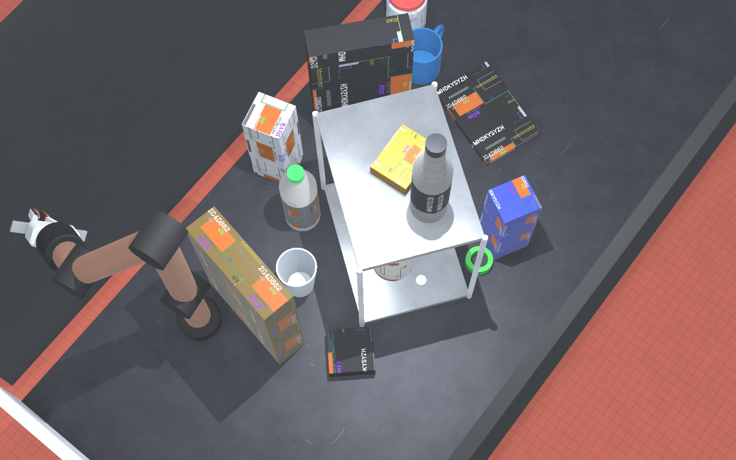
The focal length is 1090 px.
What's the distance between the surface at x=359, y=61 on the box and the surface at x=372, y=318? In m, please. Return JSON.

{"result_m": 0.46}

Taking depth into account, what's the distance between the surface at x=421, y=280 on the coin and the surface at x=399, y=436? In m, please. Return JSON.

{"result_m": 0.28}

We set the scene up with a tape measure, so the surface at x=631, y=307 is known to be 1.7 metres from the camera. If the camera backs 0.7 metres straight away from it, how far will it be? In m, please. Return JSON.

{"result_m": 2.4}

